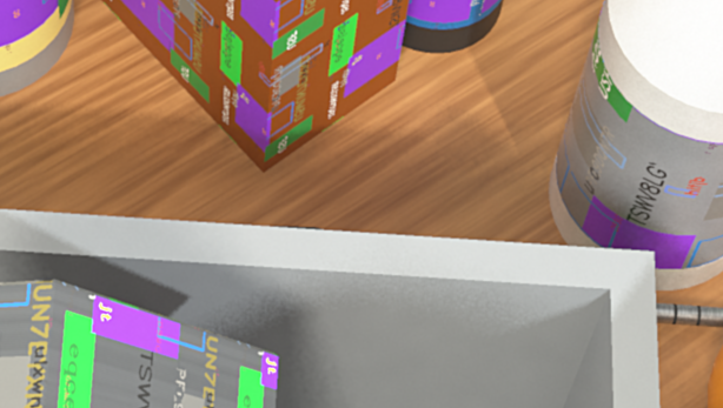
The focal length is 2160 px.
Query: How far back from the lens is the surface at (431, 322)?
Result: The camera sees the surface at (431, 322) at a depth of 0.574 meters.
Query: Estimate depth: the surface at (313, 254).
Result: Seen from the camera, the surface at (313, 254) lies at a depth of 0.552 meters.
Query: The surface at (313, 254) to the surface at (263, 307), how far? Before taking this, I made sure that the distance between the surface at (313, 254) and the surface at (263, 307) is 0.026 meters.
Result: Measured point to point, the surface at (313, 254) and the surface at (263, 307) are 0.026 meters apart.
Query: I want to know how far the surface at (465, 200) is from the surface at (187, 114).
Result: The Euclidean distance from the surface at (465, 200) to the surface at (187, 114) measures 0.093 meters.
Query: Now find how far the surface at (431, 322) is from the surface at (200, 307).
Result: Straight-line distance, the surface at (200, 307) to the surface at (431, 322): 0.06 meters.
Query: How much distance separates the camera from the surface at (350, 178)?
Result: The surface at (350, 178) is at a depth of 0.681 meters.
